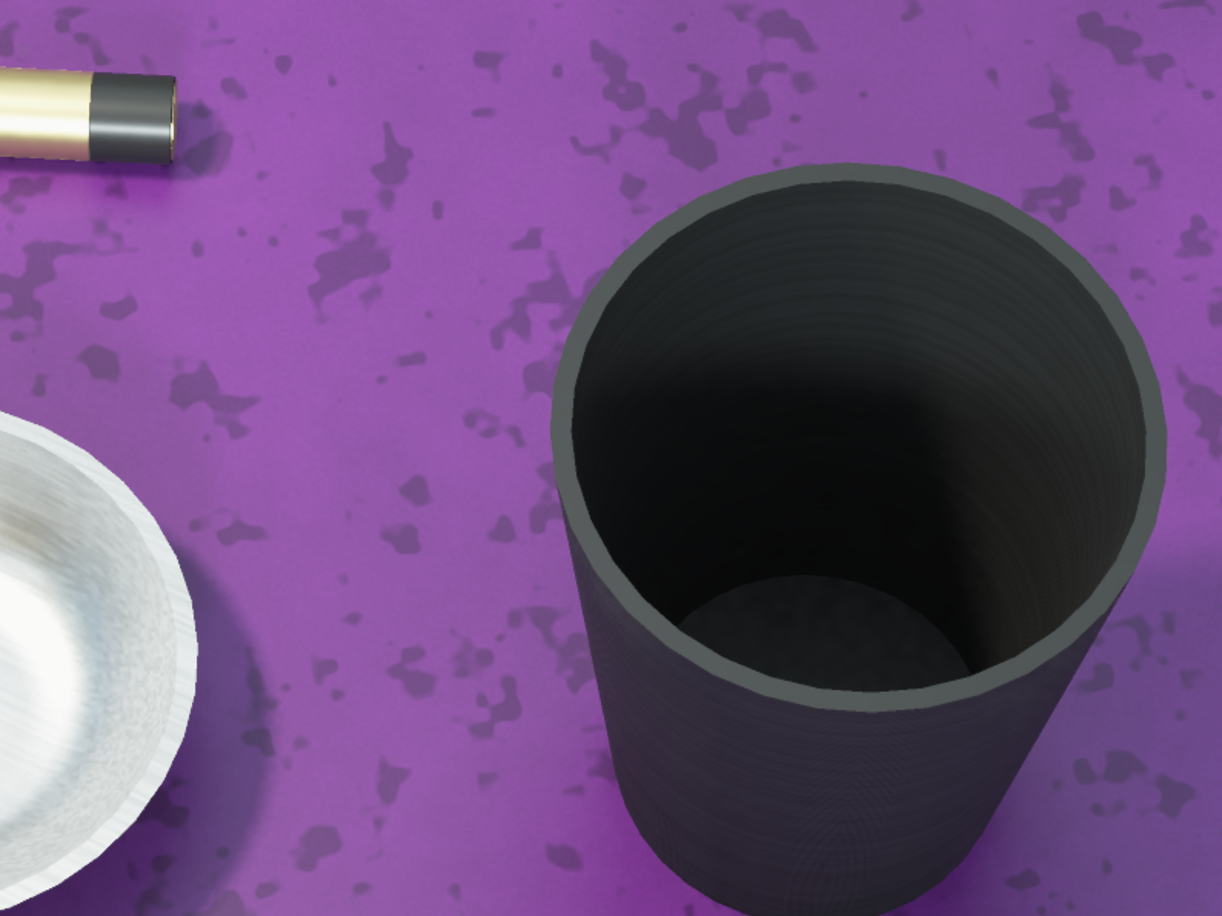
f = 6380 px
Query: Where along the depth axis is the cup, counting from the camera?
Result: 99 cm
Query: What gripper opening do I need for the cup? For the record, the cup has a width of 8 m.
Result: It looks closer to 8 cm, so I'd double-check that 8 m.
